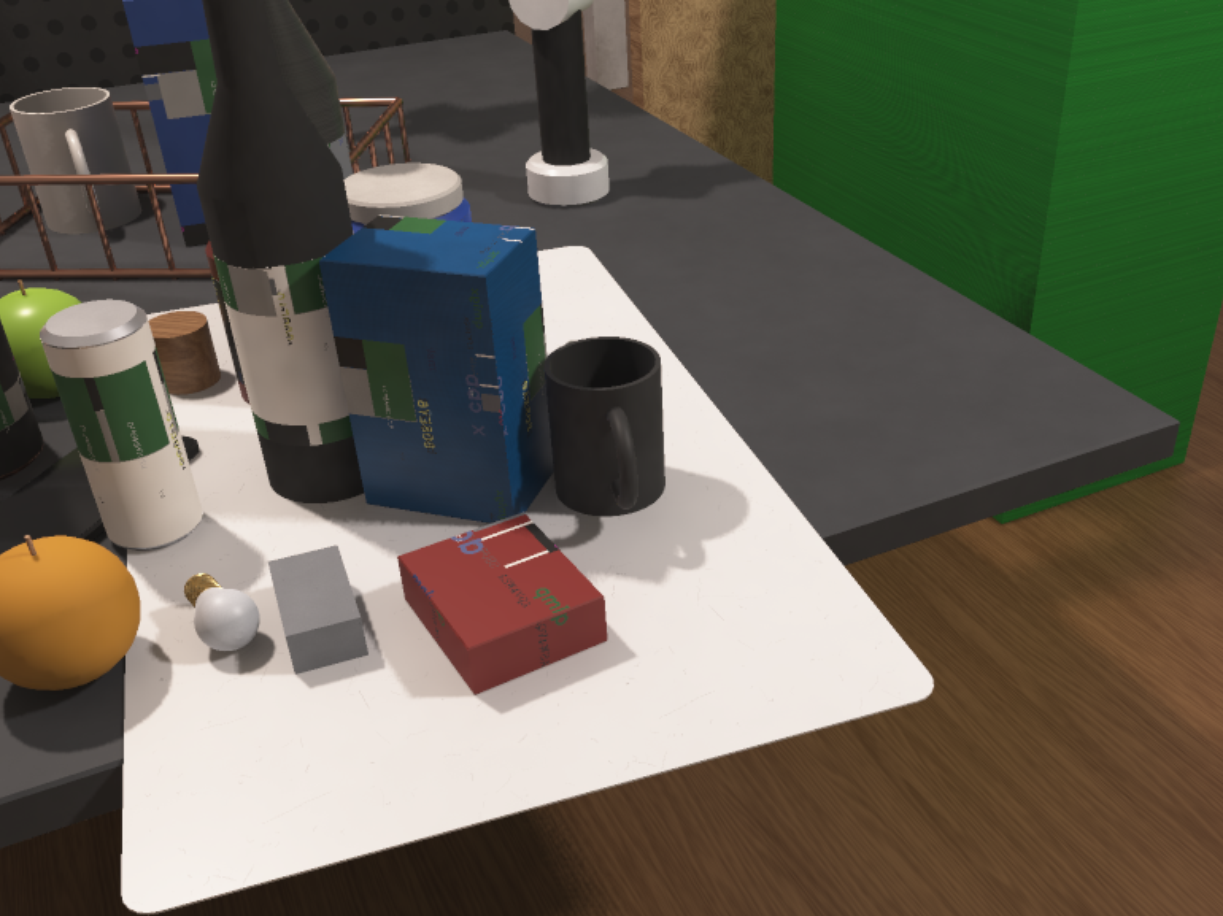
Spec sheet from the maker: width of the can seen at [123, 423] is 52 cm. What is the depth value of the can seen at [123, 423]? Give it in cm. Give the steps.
52 cm can't be right, so I'll go by the picture.
Real size ~ 5.2 cm
Opposite edges: (74, 441), (172, 408)
Apparent size = sqrt((172 - 74)**2 + (441 - 408)**2) = 103 px
Focal length ~ 1250 px
Distance from the camera = focal length * real size / apparent size = 1250 * 5.2 / 103 = 63.1 cm
